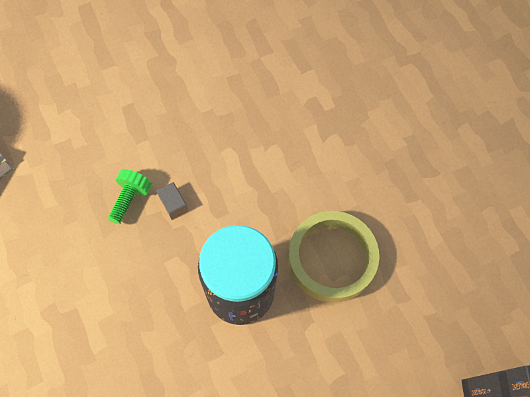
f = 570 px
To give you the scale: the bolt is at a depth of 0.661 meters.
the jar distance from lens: 0.519 meters.
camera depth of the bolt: 0.661 meters.
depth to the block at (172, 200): 0.662 meters.
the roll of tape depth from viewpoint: 0.662 meters.
